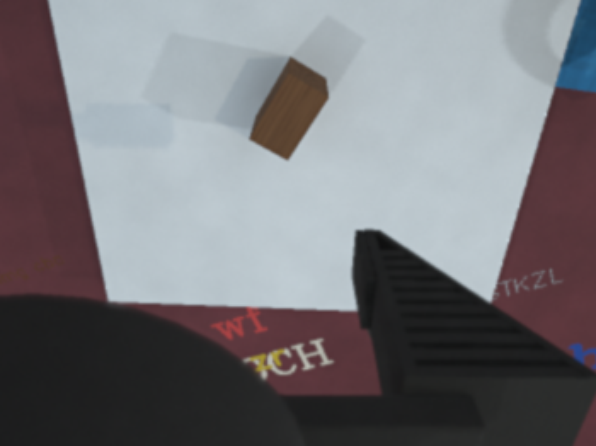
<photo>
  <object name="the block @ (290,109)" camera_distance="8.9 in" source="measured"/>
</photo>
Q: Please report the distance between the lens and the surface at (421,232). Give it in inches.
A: Approx. 12.1 in
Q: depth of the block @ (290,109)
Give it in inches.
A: 8.9 in
